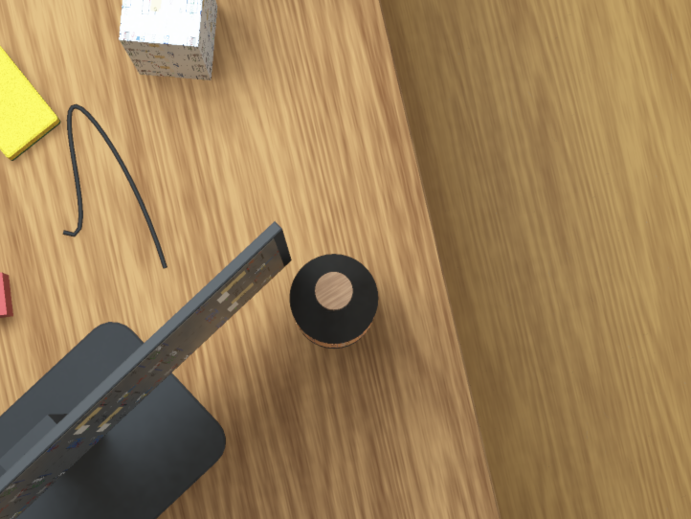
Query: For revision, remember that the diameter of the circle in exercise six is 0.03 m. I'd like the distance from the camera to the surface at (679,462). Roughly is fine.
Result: 2.6 m.
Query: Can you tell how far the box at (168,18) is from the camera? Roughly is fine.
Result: 1.8 m.
